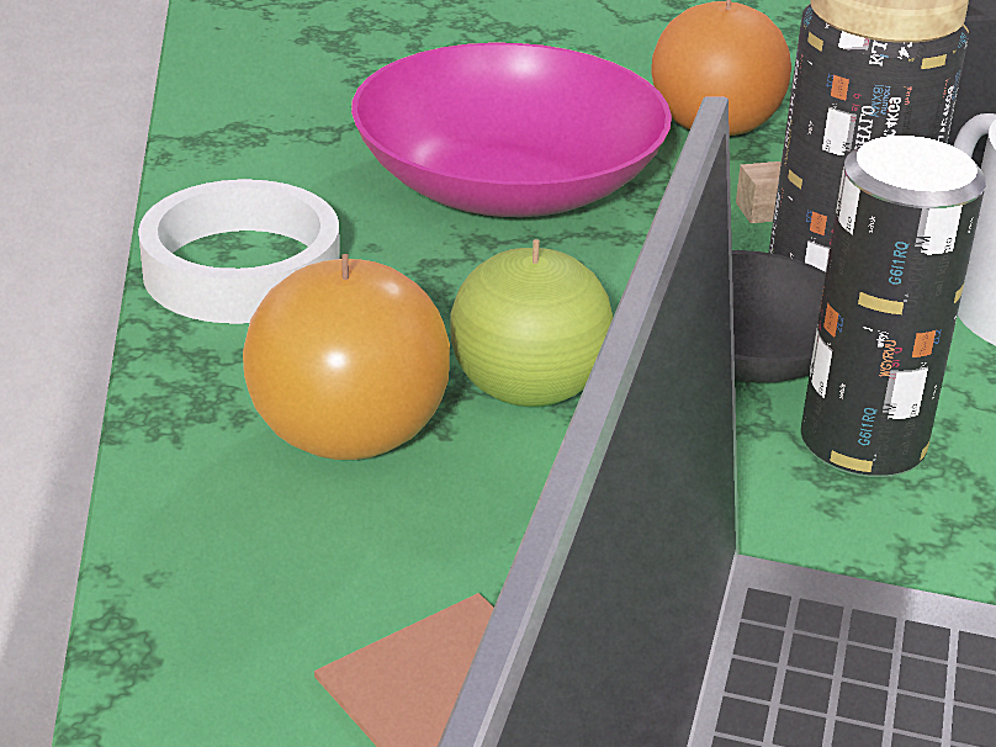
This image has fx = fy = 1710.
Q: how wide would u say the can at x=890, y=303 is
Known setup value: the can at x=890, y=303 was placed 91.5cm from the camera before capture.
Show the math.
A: Depth ≈ 91.5 cm (your figure)
Edges: (822, 292), (956, 321)
Size in pixels = √((956 - 822)² + (321 - 292)²) = 137 px
Actual size = depth · size in pixels / focal length = 91.5 · 137 / 1710 = 7.3 cm
